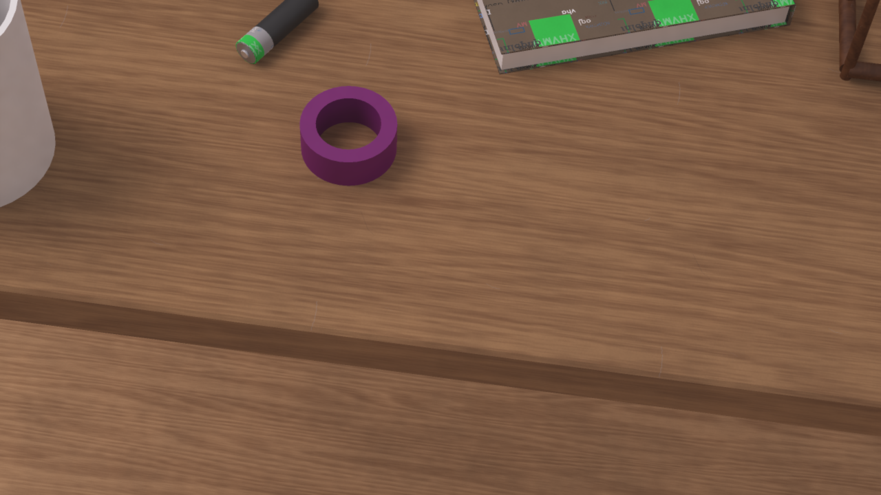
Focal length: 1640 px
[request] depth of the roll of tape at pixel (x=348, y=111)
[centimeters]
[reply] 81.8 centimeters
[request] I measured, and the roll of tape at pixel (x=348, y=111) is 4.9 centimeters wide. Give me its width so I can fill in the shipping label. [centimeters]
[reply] 4.9 centimeters
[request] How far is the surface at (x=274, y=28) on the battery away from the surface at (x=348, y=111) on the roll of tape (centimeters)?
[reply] 6.7 centimeters
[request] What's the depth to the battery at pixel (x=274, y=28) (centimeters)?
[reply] 88.3 centimeters
